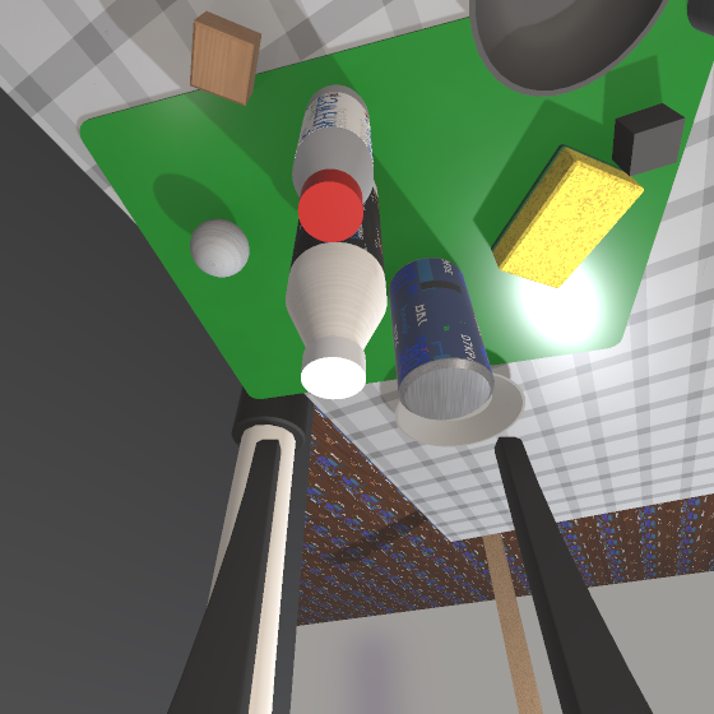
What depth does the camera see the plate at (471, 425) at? 519 millimetres
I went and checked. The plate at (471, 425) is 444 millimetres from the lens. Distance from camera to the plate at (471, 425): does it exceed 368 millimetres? yep
